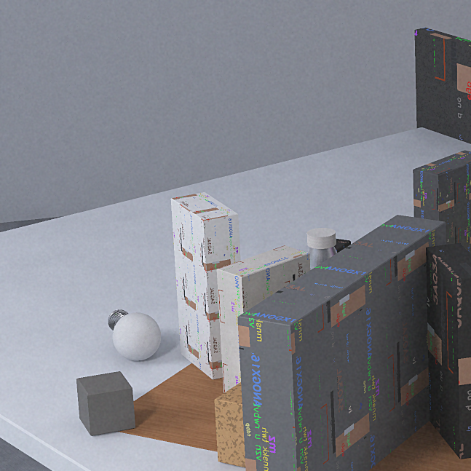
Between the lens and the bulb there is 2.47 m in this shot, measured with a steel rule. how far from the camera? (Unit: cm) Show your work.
Distance ≈ 247.0 cm (your figure)
No estimate is needed, so the answer is 247.0 cm.
